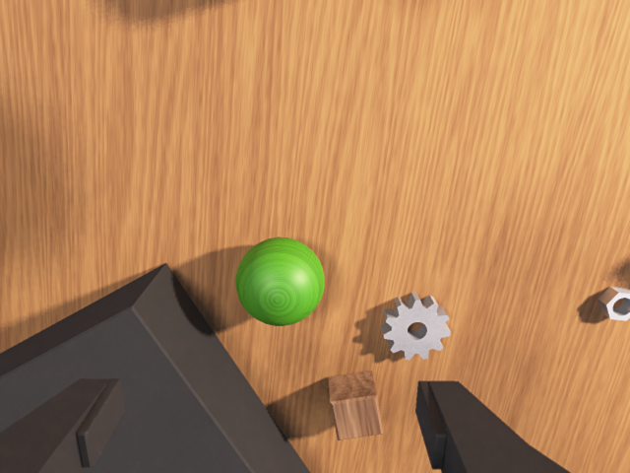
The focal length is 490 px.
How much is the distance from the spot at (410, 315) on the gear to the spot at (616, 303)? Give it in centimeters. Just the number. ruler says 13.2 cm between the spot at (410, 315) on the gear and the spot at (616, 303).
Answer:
13.2
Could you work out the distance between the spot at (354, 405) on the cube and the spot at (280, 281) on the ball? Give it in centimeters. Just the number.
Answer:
10
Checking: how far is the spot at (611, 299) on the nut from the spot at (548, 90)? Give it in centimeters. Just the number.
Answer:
13.2
